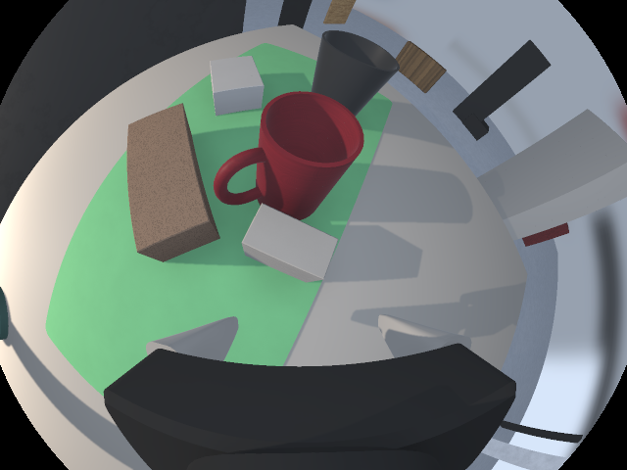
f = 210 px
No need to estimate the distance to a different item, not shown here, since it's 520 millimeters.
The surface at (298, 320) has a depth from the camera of 180 millimeters.
